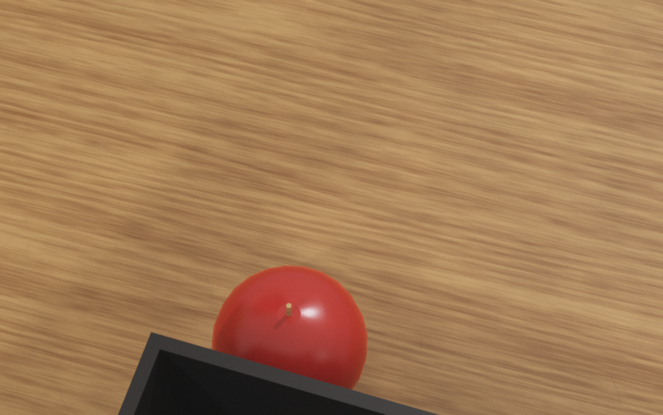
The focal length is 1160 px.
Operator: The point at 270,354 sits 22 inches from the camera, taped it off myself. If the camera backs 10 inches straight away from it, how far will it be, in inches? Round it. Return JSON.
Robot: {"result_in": 32}
